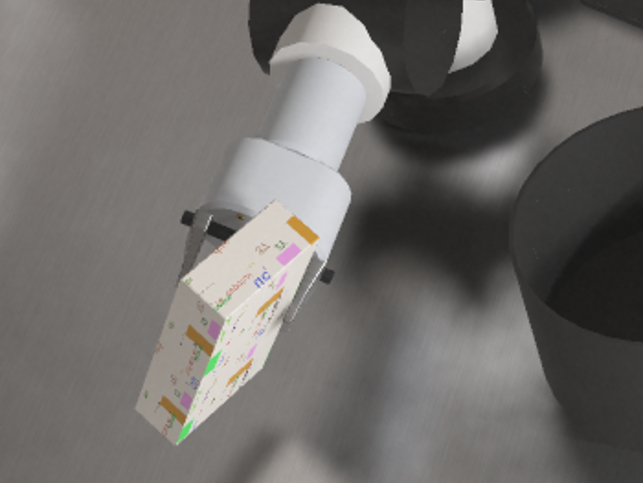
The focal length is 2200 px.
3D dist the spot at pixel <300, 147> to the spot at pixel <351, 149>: 0.7 ft
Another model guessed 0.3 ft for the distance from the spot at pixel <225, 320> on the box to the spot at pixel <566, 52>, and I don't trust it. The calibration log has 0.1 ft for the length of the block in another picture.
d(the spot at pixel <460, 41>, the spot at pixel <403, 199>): 0.4 ft
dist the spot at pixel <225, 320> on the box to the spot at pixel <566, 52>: 1.6 ft
